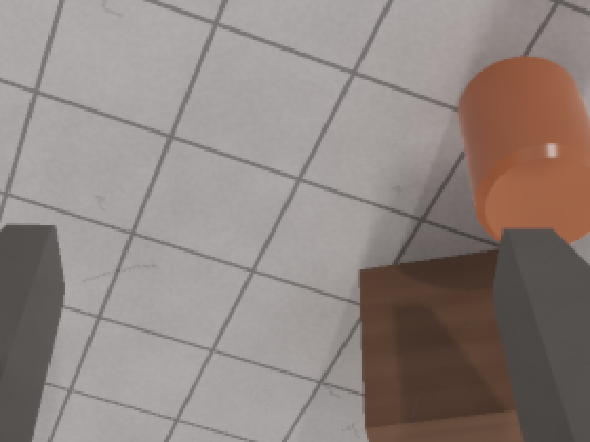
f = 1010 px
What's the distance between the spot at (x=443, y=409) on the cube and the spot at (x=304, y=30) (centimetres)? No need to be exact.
6
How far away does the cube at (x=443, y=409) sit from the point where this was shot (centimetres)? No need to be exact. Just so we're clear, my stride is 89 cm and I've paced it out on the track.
14
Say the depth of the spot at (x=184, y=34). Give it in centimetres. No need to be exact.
14
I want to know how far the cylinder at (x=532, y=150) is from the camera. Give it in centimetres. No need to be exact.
12
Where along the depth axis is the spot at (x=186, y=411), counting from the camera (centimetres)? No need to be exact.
19
